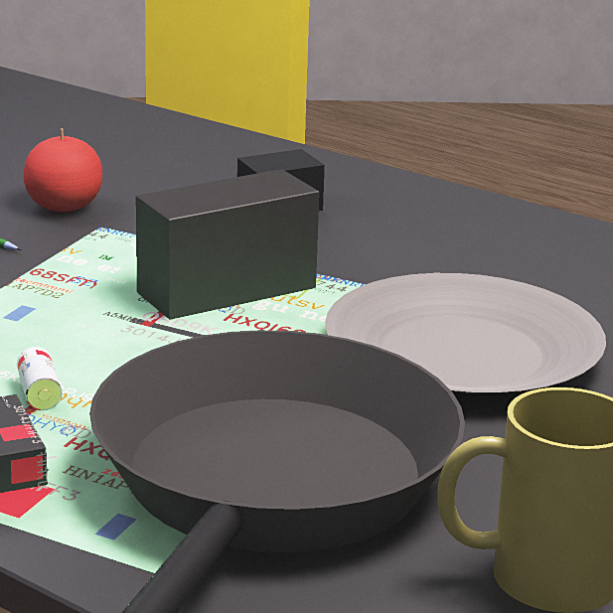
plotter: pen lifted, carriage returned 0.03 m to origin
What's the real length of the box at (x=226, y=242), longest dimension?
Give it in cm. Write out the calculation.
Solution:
Distance ≈ 133.5 cm
Edge pixels: (136, 260), (317, 227)
Size in pixels = √((317 − 136)² + (260 − 227)²) = 184 px
Focal length ≈ 1670 px
True size = distance × size in pixels / focal length = 133.5 × 184 / 1670 = 14.7 cm
